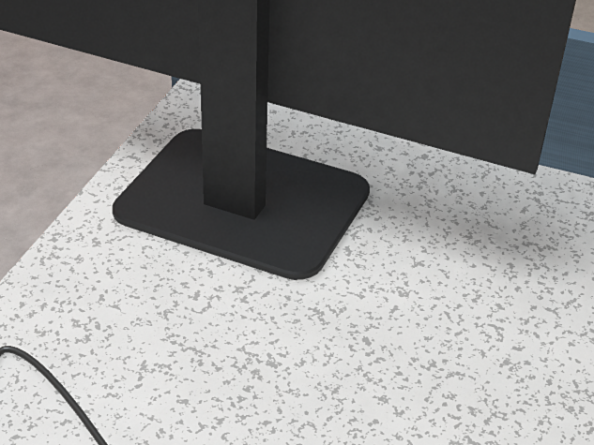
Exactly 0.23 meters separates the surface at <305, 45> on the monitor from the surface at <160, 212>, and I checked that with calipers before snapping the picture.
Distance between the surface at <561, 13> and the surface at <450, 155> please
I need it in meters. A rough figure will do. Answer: 0.35 meters
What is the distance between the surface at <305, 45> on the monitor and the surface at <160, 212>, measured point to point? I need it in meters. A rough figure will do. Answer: Straight line: 0.23 meters.
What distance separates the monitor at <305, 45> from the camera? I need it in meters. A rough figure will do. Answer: That's 0.94 meters.
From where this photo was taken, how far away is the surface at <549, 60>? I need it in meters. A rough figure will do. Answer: 0.85 meters.
